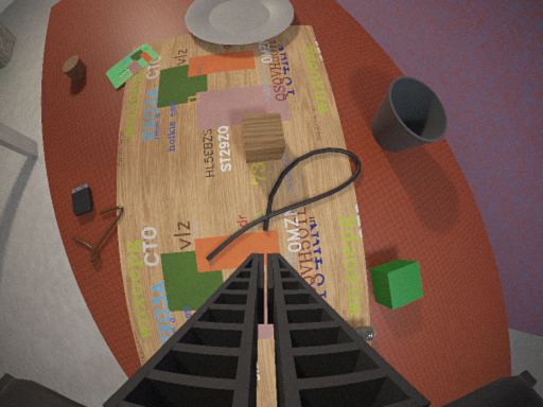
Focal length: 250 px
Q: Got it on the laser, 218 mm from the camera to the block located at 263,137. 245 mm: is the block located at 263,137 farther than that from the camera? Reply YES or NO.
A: NO
